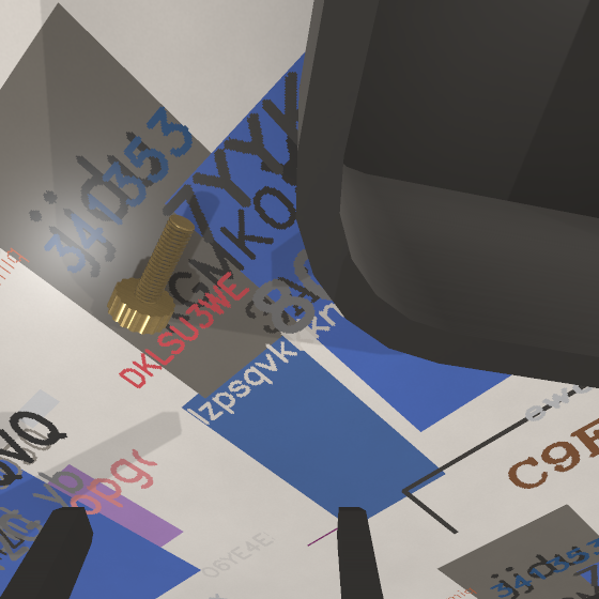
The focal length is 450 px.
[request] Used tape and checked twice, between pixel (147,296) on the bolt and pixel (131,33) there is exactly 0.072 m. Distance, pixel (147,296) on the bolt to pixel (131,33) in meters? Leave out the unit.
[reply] 0.072
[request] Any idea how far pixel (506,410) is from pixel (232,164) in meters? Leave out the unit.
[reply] 0.139
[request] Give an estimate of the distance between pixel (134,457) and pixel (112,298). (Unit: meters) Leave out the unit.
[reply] 0.086
